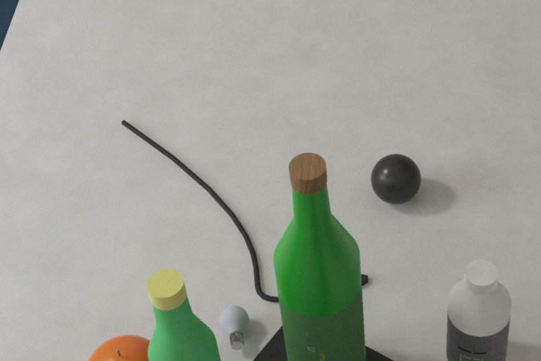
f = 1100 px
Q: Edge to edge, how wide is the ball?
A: The ball has a width of 2.2 inches.
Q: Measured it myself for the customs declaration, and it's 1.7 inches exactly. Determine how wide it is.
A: Width-wise, the ball comes in at 1.7 inches.
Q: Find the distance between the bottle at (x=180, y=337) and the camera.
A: The camera sees the bottle at (x=180, y=337) at a depth of 28.1 inches.
